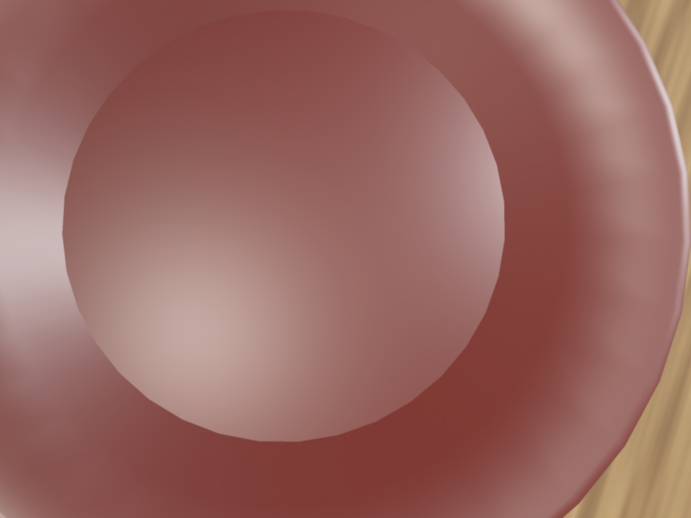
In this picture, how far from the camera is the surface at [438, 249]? 0.302 meters
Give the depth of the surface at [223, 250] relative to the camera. 0.301 meters
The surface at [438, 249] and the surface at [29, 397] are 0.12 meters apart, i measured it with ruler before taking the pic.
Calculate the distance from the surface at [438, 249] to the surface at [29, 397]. 0.12 meters
